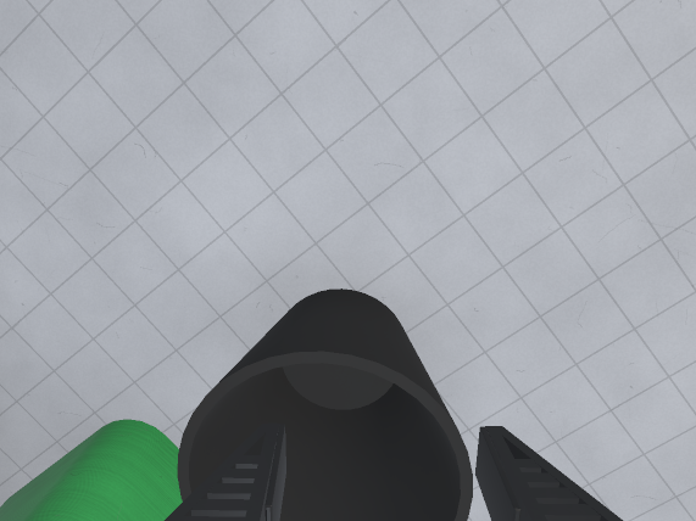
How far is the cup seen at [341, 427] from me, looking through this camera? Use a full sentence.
The depth of the cup seen at [341, 427] is 197 millimetres.
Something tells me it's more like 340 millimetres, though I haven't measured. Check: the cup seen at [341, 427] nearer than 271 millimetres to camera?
Yes.
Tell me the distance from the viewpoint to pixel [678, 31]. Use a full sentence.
The camera is separated from pixel [678, 31] by 166 millimetres.
